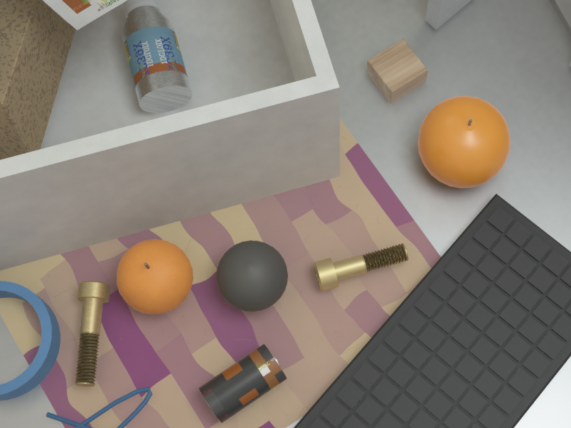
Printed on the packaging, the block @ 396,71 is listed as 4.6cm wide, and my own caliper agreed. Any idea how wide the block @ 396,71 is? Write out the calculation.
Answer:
Real size ≈ 4.6 cm (as stated)
Answer: 4.6 cm
